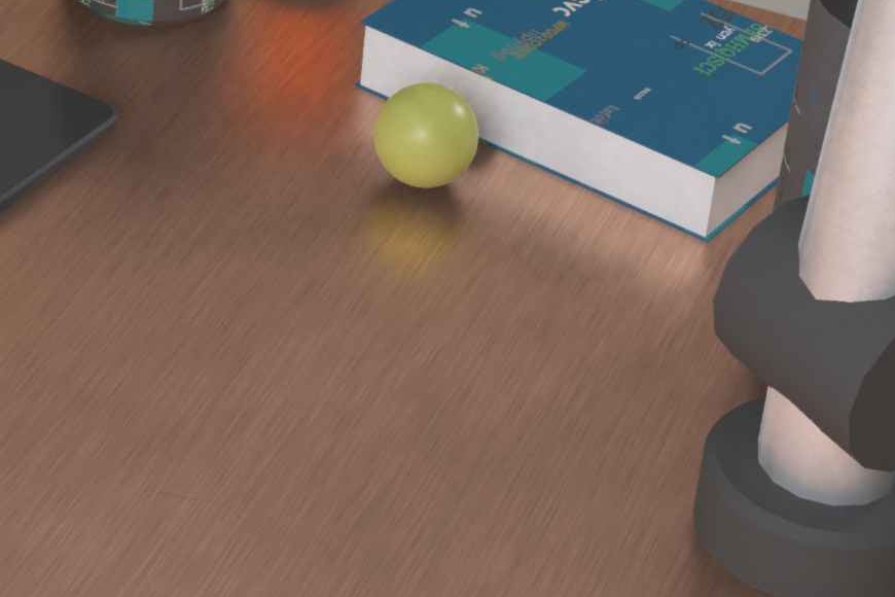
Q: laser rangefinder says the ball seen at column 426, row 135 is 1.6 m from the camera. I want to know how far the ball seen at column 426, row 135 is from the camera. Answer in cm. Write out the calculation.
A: Distance from the camera = 160.0 cm (given)
There's nothing to calculate: the depth is 160.0 cm.
